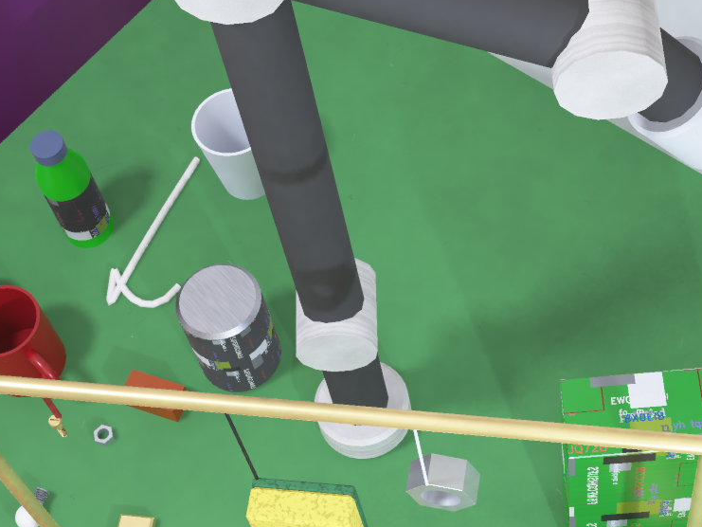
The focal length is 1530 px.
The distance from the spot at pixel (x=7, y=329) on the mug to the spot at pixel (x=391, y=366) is 359 mm.
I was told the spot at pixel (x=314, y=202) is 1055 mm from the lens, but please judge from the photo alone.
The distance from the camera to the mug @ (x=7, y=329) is 1423 mm.
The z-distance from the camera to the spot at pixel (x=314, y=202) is 1008 mm.
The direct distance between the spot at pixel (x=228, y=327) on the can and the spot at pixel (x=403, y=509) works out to 214 mm.
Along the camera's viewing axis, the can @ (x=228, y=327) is 1285 mm out.
